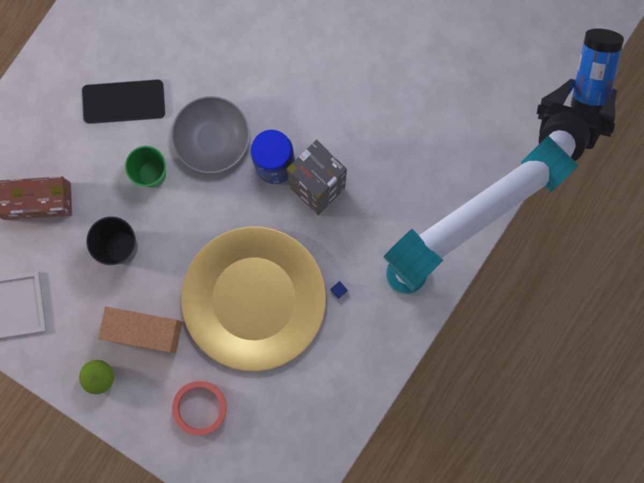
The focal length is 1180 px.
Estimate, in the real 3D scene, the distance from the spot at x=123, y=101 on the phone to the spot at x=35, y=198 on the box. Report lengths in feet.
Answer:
0.8 feet
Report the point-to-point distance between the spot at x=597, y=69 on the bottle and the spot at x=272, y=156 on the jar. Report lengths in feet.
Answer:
1.8 feet
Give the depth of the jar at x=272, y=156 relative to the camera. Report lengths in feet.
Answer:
6.7 feet
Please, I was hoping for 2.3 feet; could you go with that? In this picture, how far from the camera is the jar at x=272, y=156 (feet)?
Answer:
6.7 feet
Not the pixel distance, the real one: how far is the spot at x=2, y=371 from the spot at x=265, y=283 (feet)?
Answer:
1.7 feet
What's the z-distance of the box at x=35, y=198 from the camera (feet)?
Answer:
6.9 feet
